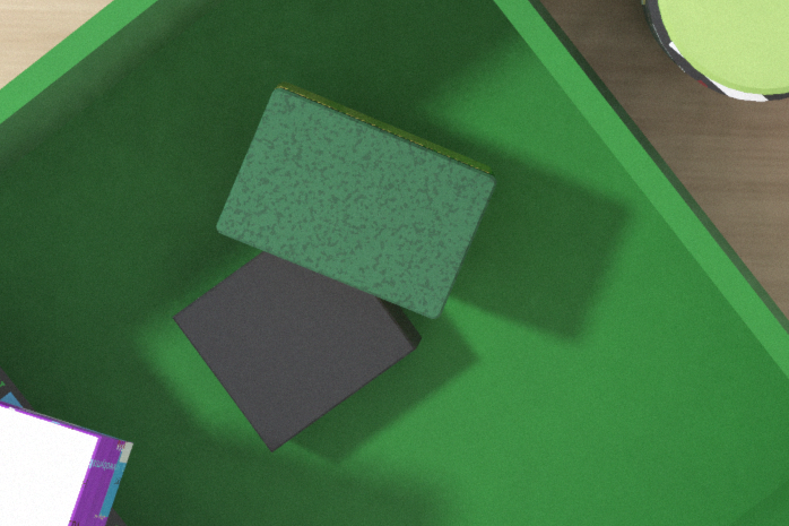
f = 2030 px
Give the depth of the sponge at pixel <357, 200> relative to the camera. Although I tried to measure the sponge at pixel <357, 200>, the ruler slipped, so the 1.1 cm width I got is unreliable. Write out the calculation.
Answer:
Physical size ≈ 5.8 cm
Edges: (327, 275), (389, 124)
Size in the image = √((389 - 327)² + (275 - 124)²) = 163 px
Depth = focal length · physical size / size in the image = 2030 · 5.8 / 163 = 72.2 cm
